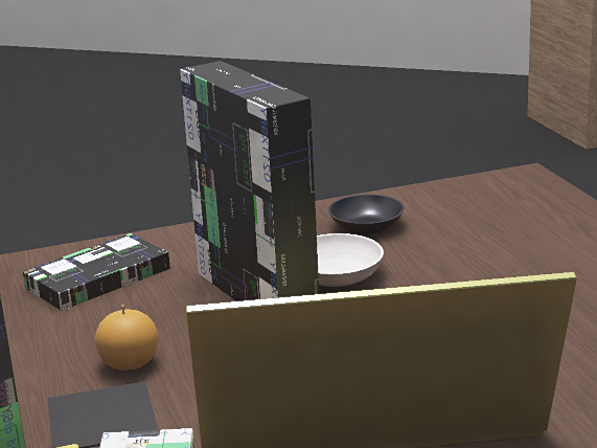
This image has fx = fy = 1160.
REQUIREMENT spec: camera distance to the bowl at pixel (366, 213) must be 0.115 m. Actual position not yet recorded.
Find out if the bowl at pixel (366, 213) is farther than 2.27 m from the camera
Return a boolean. false
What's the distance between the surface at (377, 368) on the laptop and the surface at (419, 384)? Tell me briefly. 0.046 m or so.
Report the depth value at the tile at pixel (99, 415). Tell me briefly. 1.172 m from the camera.
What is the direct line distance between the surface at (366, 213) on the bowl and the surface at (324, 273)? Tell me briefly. Somewhere around 0.248 m.
